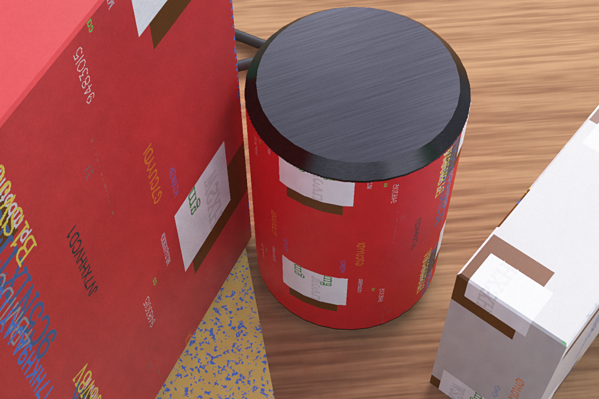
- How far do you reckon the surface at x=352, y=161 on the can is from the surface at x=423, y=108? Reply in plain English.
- It comes to 31 millimeters.
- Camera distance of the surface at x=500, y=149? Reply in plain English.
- It's 446 millimeters away.
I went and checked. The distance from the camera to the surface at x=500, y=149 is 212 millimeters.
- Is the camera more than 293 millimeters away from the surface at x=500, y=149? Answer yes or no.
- no
